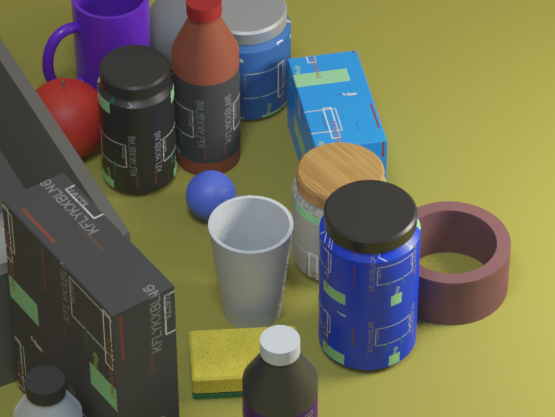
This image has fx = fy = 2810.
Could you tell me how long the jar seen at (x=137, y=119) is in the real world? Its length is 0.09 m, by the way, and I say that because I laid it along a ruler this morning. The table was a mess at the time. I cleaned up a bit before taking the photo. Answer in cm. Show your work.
Real span = 9.0 cm (as stated)
So the length is 9.0 cm.
